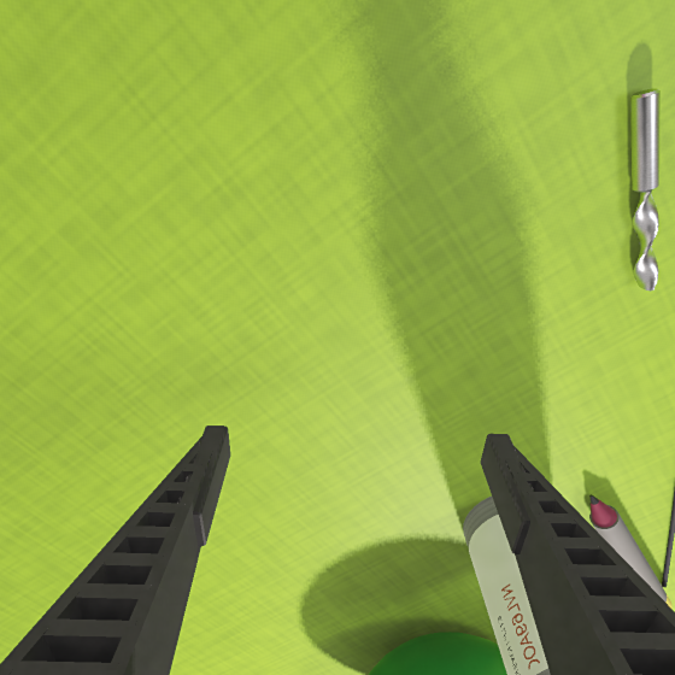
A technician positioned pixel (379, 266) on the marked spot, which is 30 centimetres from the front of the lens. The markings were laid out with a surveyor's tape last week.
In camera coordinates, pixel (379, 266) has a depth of 30 centimetres.
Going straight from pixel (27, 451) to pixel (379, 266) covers 29.8 centimetres.
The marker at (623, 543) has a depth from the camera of 39.8 centimetres.
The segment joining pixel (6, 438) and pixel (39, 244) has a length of 16.2 centimetres.
